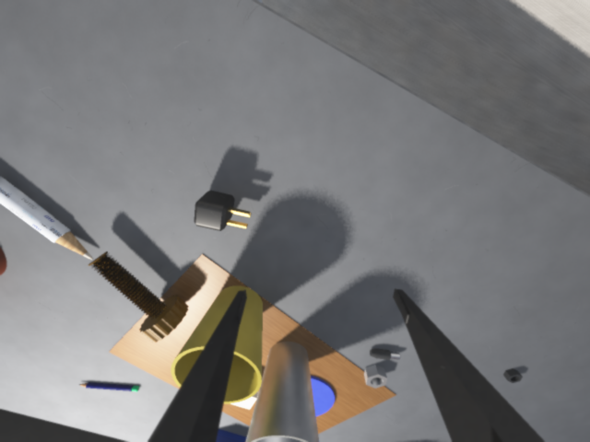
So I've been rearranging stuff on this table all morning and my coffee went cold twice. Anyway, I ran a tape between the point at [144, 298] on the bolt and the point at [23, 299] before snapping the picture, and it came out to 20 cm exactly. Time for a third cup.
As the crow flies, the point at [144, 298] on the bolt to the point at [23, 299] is 20 cm.
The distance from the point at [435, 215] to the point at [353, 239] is 9 cm.
